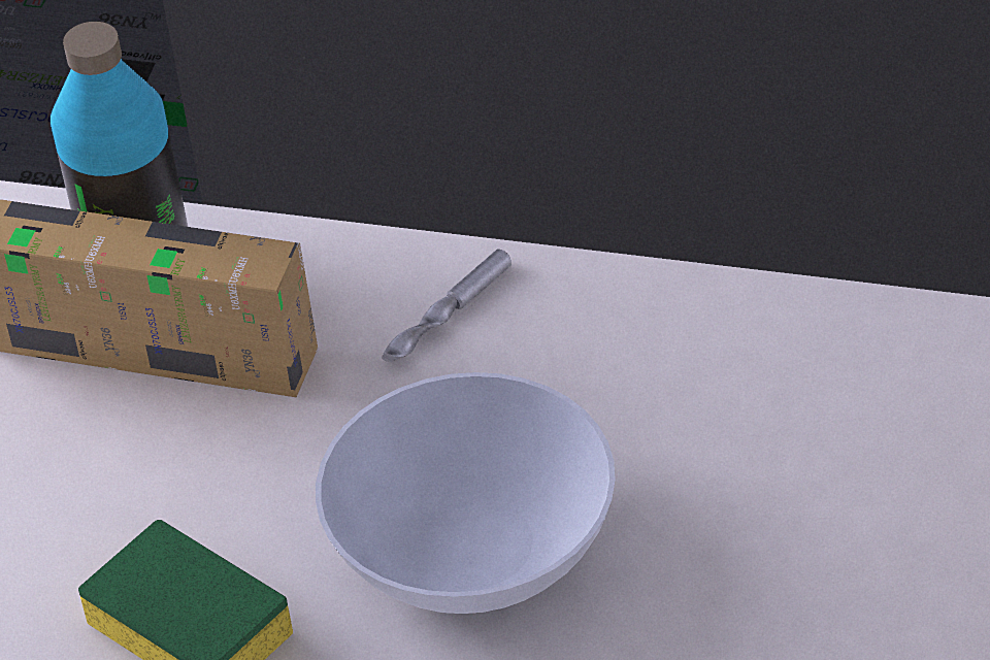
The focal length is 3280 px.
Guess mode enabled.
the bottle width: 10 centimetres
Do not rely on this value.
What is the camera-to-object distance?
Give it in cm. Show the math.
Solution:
Real size ~ 6.2 cm
Endpoints: (55, 141), (165, 118)
Size in pixels = sqrt((165 - 55)**2 + (141 - 118)**2) = 112 px
Depth = focal length * real size / size in pixels = 3280 * 6.2 / 112 = 181.6 cm
